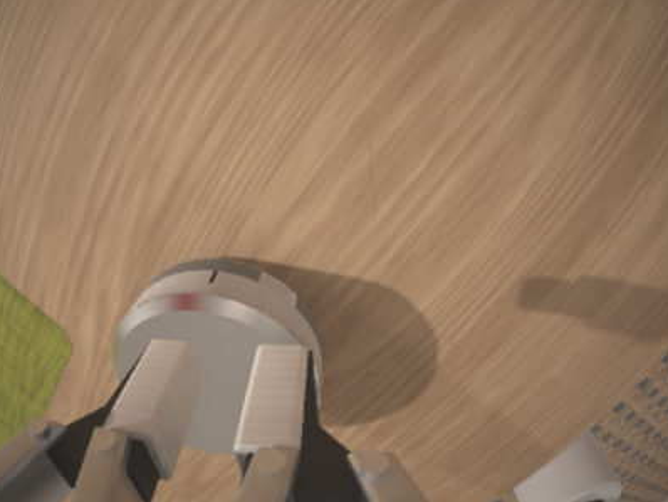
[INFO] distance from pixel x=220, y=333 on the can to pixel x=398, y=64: 109 mm
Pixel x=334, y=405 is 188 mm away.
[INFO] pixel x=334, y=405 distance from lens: 188 mm
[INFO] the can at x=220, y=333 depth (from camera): 126 mm
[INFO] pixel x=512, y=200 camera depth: 146 mm
